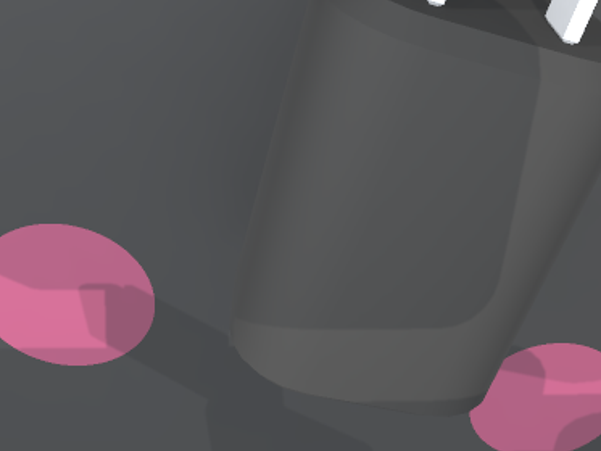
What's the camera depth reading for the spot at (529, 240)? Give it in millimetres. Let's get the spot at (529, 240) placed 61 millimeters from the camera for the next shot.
77 millimeters
